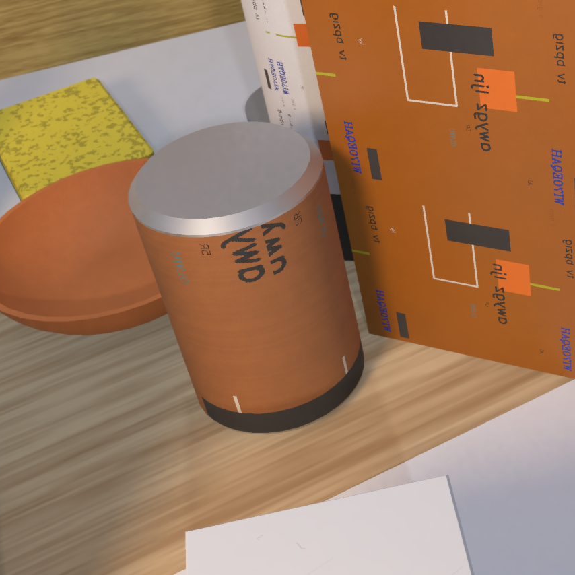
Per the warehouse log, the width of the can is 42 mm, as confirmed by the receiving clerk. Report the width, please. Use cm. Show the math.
Physical size = 4.2 cm (from the question)
Answer: 4.2 cm
